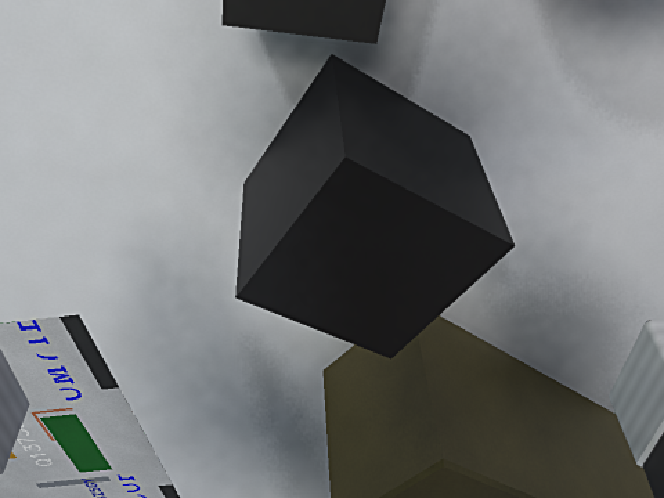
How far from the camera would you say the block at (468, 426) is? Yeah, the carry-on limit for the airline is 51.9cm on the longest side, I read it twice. About 20.5cm.
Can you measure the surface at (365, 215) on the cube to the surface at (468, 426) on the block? Straight line: 9.6cm.
